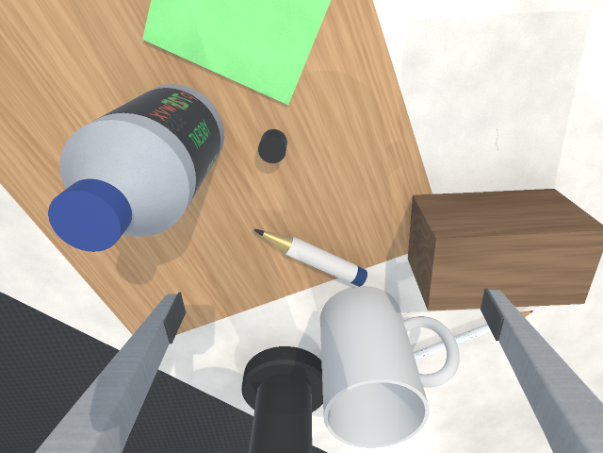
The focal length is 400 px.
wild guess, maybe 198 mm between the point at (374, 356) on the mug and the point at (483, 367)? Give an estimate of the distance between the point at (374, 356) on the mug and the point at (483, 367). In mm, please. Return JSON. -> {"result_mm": 197}
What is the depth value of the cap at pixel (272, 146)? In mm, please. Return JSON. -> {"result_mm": 290}
